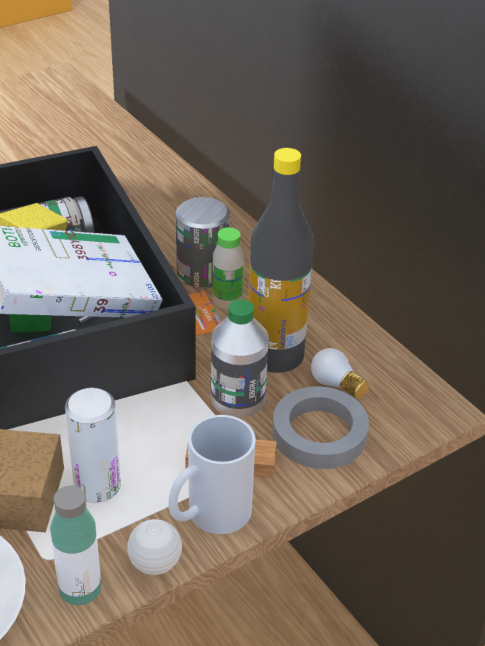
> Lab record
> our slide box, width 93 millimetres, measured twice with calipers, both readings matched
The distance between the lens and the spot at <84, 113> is 1857 millimetres.
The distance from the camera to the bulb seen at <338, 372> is 1307 millimetres.
